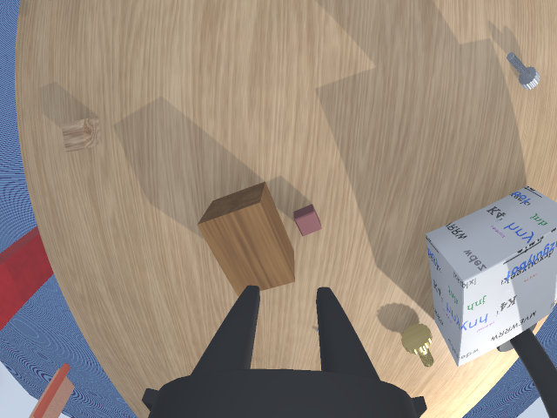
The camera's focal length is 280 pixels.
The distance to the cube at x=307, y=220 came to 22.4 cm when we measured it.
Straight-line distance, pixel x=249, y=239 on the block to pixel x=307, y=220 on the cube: 5.3 cm.
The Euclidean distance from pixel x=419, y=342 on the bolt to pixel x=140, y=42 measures 42 cm.
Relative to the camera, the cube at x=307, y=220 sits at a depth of 22.4 cm.
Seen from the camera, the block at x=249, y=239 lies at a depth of 19.9 cm.
